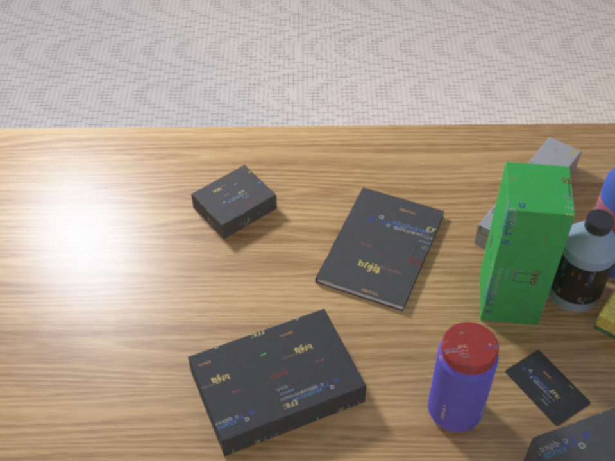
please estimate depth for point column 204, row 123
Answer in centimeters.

The depth is 253.2 centimeters.

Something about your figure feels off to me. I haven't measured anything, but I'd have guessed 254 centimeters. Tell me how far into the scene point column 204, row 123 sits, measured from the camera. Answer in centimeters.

About 253.2 centimeters.

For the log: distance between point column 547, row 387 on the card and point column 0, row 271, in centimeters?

About 69.3 centimeters.

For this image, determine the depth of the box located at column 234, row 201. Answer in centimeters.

Around 115 centimeters.

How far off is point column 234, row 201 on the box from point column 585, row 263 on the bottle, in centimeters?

Roughly 45 centimeters in a straight line.

